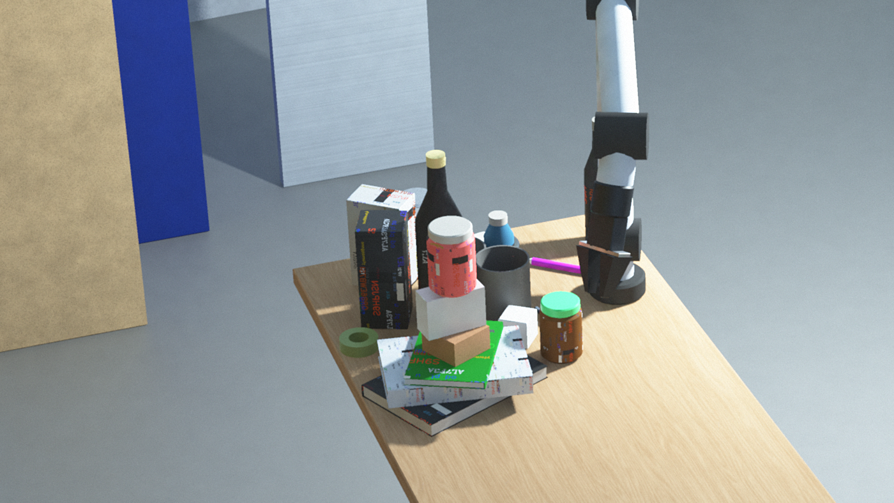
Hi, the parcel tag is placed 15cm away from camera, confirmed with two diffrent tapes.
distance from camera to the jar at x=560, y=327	431cm.
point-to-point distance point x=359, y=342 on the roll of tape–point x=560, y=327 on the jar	34cm.
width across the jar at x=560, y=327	7cm.
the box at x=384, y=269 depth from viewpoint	441cm.
